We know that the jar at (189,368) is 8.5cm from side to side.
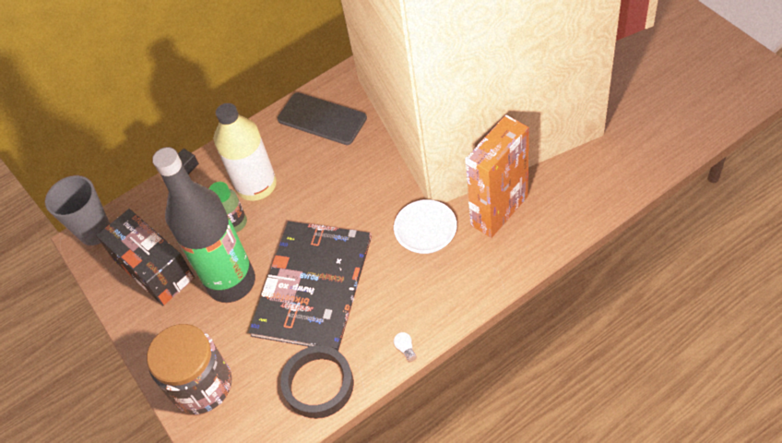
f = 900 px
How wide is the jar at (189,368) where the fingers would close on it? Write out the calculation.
True span ~ 8.5 cm (your figure)
There's nothing to calculate: the width is 8.5 cm.
